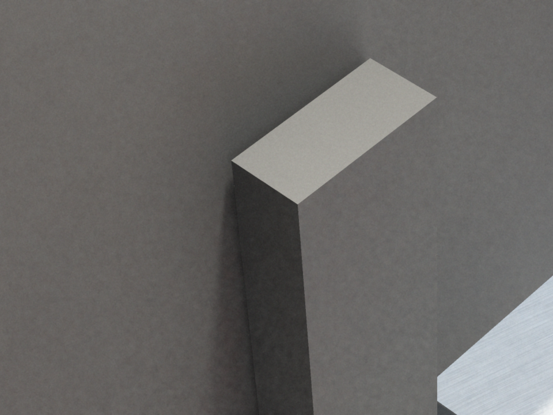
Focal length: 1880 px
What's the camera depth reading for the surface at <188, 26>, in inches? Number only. 18.4
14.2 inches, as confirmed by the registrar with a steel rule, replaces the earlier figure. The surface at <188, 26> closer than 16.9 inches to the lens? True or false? true
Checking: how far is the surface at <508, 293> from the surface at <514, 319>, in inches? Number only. 4.7
